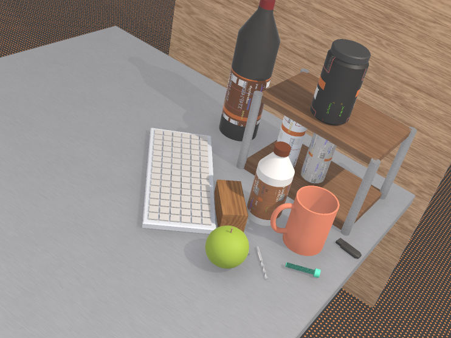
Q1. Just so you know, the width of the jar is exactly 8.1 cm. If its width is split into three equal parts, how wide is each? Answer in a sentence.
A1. Going by the figure you gave, it's 2.7 cm.

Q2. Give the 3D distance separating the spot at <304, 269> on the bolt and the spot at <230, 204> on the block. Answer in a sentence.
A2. In the real scene, the spot at <304, 269> on the bolt and the spot at <230, 204> on the block are separated by 19.6 cm, point to point.

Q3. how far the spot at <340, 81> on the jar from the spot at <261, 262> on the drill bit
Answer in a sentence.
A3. A string stretched from the spot at <340, 81> on the jar to the spot at <261, 262> on the drill bit would measure 37.9 cm.

